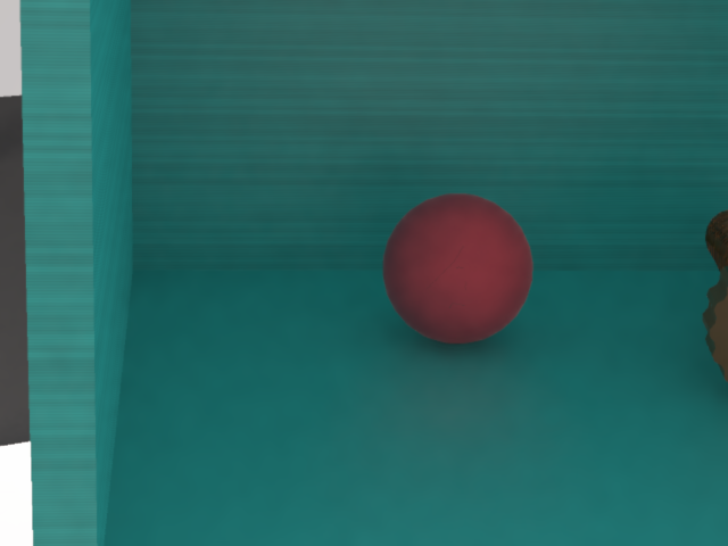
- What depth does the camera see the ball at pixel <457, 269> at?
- 19 in
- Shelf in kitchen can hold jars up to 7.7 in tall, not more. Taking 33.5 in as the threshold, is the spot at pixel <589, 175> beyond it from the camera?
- no
